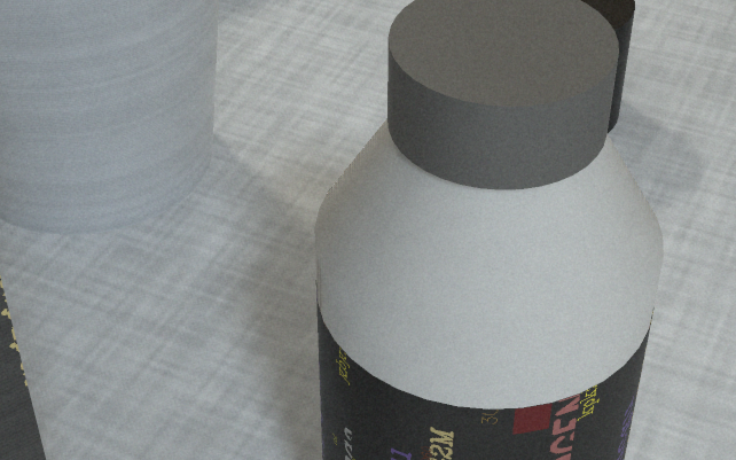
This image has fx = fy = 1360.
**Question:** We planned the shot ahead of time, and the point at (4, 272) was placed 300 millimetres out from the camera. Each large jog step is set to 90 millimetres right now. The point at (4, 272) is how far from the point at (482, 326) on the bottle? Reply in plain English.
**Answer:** Going straight from the point at (482, 326) on the bottle to the point at (4, 272) covers 155 millimetres.

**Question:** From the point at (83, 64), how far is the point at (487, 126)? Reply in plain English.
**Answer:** Straight-line distance, the point at (83, 64) to the point at (487, 126): 132 millimetres.

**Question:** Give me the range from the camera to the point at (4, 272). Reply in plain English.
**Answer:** The depth of the point at (4, 272) is 300 millimetres.

